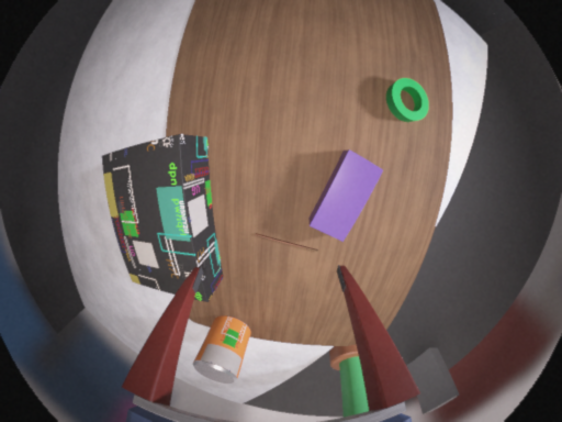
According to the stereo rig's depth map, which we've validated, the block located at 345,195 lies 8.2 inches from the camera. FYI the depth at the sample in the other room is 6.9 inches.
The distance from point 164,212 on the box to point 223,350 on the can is 9.3 inches.
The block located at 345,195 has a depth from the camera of 8.2 inches.
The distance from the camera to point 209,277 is 9.6 inches.
